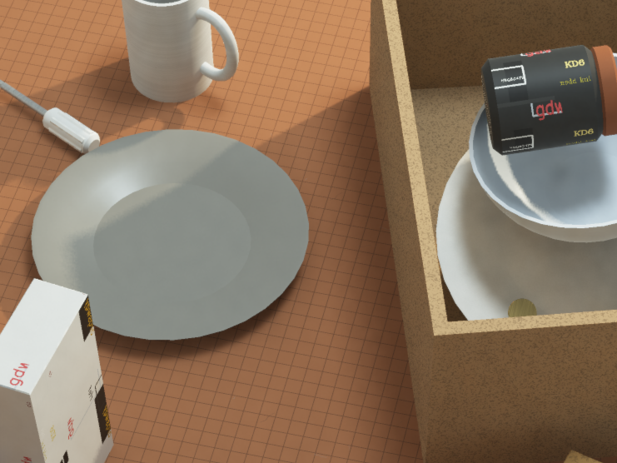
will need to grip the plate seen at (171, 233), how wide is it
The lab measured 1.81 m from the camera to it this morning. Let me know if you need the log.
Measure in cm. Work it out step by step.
Depth ~ 181.0 cm (from the question)
Edges: (32, 234), (308, 234)
Span in pixels = 308 - 32 = 276 px
Focal length ~ 1910 px
Real span = depth * span in pixels / focal length = 181.0 * 276 / 1910 = 26.2 cm
